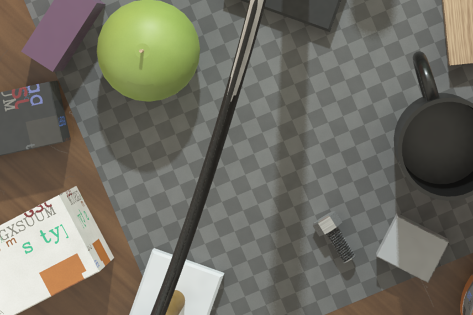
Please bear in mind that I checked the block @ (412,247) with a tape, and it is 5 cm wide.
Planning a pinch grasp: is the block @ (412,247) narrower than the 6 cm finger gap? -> yes
